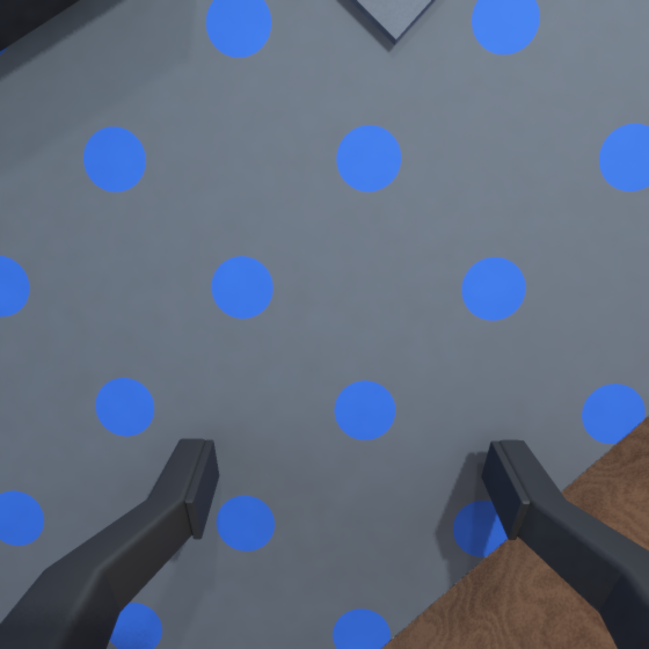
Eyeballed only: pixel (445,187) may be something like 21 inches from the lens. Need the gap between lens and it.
5.1 inches from the camera.

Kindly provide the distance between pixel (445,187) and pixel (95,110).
About 4.6 inches apart.

